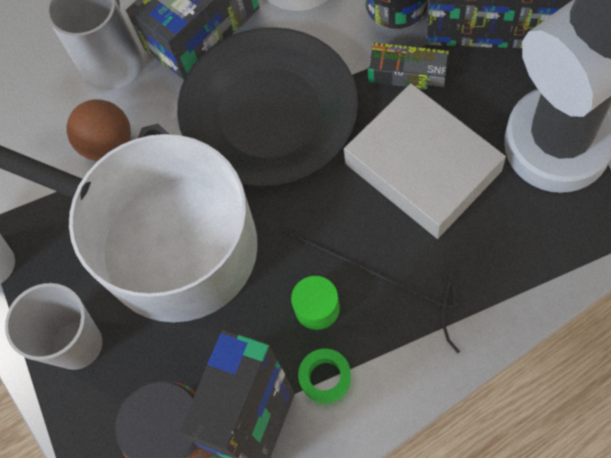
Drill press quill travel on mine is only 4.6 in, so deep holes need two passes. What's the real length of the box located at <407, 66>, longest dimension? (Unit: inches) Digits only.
3.4

